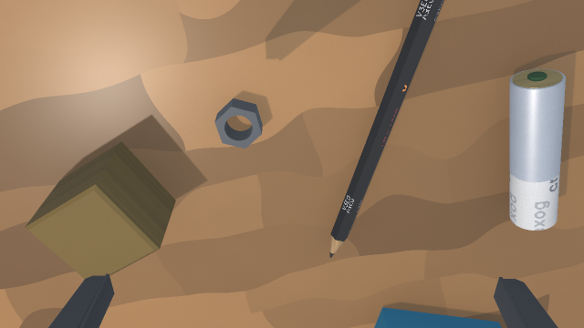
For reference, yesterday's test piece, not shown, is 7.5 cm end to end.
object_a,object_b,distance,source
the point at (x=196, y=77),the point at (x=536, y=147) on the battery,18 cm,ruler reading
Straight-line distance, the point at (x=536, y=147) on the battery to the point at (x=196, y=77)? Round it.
18 cm
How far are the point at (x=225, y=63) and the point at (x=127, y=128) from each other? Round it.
7 cm
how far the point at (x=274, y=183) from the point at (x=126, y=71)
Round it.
10 cm
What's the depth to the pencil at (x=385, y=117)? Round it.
25 cm
